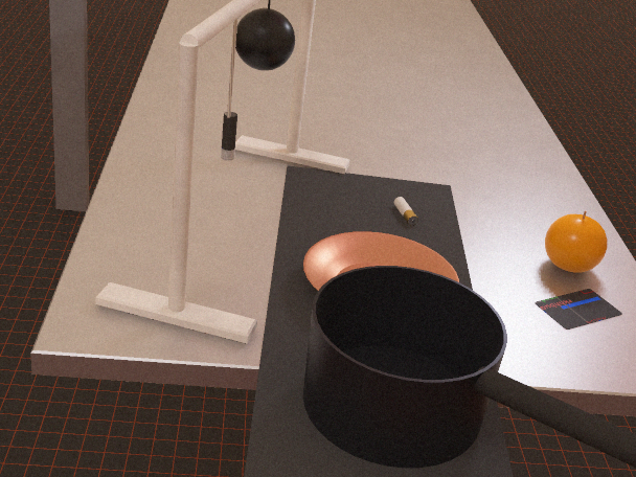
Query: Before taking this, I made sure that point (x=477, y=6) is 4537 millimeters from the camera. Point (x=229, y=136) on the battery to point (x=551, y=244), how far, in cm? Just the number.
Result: 40.1
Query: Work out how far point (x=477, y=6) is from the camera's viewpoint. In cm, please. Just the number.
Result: 453.7
